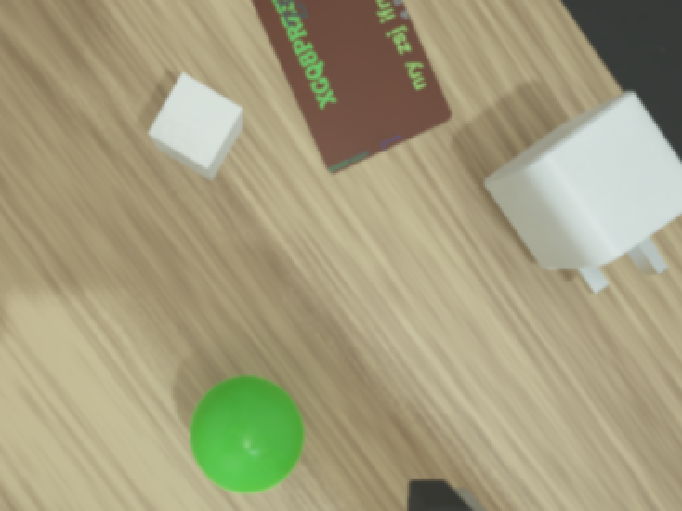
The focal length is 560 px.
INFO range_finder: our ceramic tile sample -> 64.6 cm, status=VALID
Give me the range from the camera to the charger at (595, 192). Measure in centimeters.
20.4
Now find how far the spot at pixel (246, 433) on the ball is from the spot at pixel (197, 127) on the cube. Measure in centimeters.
10.9
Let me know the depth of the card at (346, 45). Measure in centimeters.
23.6
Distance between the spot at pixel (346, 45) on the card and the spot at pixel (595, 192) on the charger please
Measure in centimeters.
10.7
